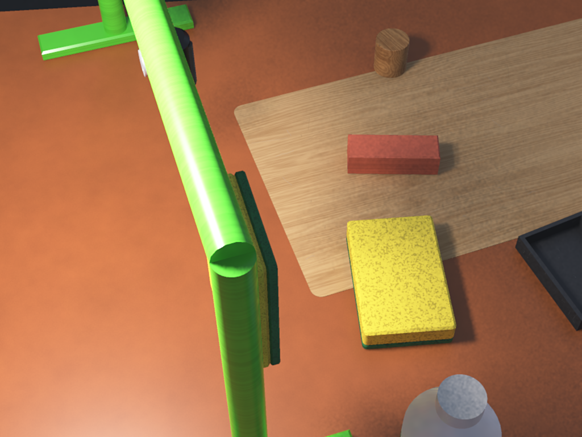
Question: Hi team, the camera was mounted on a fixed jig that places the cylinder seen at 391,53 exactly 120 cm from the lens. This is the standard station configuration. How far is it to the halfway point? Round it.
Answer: That would be 60 cm.

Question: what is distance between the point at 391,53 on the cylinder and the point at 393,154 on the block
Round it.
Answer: It comes to 16 cm.

